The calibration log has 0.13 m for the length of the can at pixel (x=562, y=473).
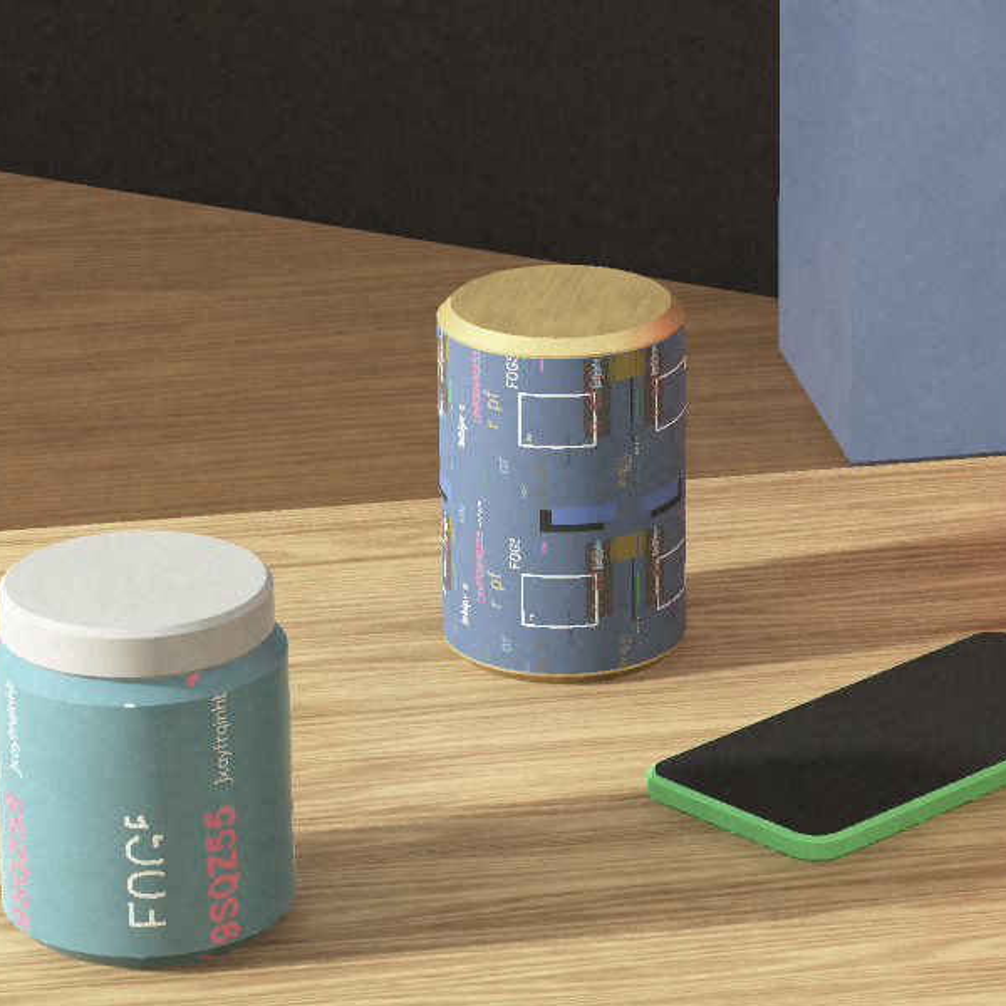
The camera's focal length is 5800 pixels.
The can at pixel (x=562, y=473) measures 0.08 m across.
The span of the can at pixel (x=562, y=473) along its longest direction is 0.13 m.
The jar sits 1.58 m from the camera.
